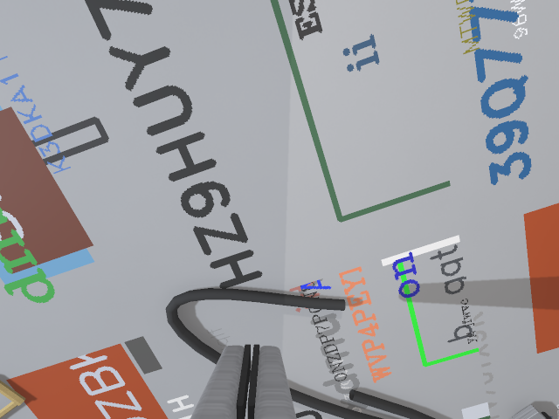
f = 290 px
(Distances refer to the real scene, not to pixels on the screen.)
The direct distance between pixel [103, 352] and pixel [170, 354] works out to 3 centimeters.
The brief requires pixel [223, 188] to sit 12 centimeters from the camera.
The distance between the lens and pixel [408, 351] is 14 centimeters.
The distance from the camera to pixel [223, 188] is 11 centimeters.
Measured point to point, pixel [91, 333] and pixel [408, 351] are 15 centimeters apart.
